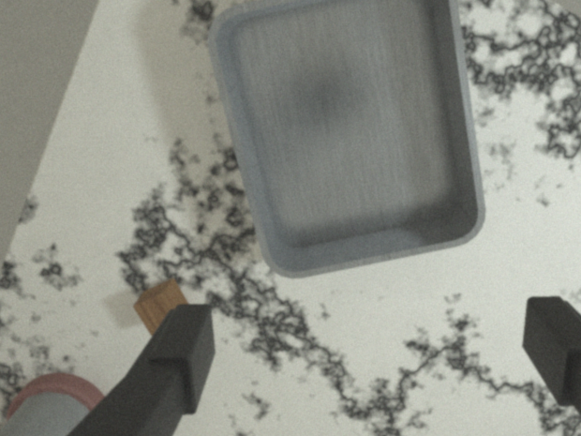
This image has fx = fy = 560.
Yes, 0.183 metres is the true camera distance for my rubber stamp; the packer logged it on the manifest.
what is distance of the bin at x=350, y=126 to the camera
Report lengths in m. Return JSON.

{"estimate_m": 0.459}

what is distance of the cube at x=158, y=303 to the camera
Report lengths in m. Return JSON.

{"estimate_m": 0.483}

